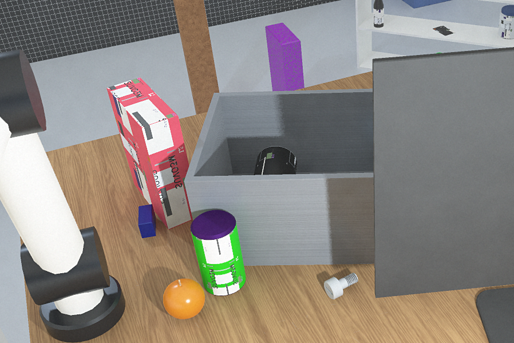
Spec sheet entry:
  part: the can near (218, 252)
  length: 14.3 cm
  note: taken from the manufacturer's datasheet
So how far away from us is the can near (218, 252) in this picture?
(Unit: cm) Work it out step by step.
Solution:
Physical span = 14.3 cm (from the question)
Edge pixels: (210, 211), (225, 295)
Span in pixels = √((225 - 210)² + (295 - 211)²) = 85 px
Focal length ≈ 670 px
Depth = focal length × physical span / span in pixels = 670 × 14.3 / 85 = 112.7 cm
